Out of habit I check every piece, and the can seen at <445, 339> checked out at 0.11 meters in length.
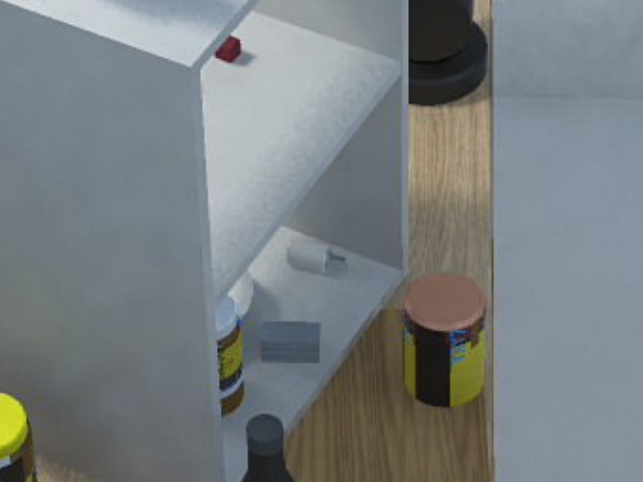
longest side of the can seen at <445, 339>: 0.11 meters
